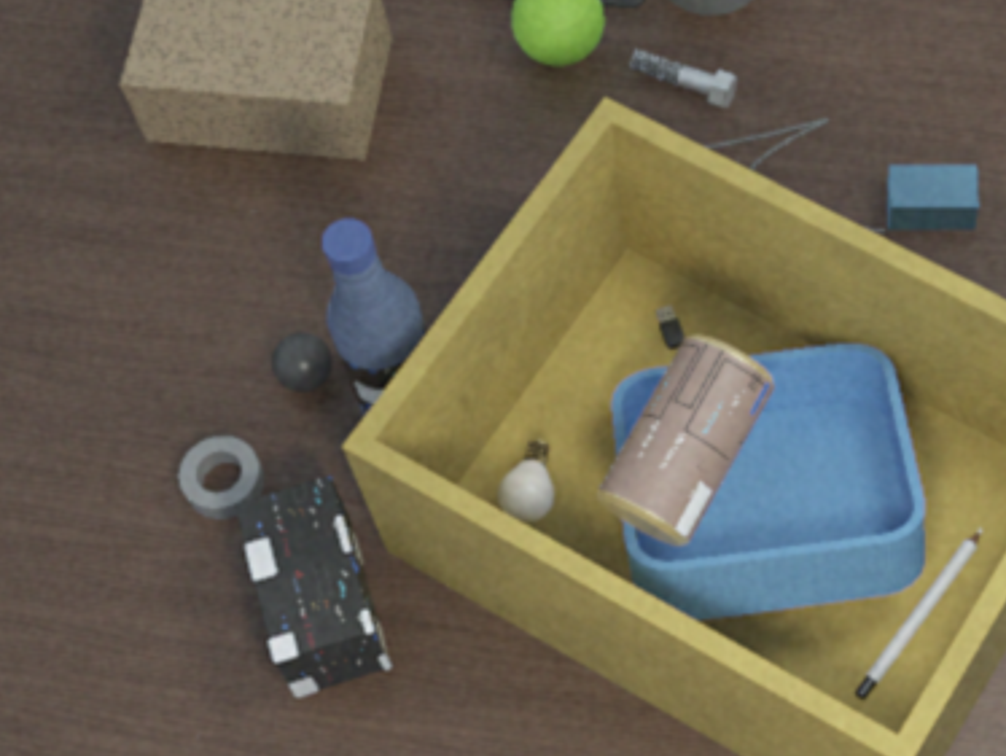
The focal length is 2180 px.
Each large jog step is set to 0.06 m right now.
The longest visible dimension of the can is 0.12 m.
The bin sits 1.48 m from the camera.
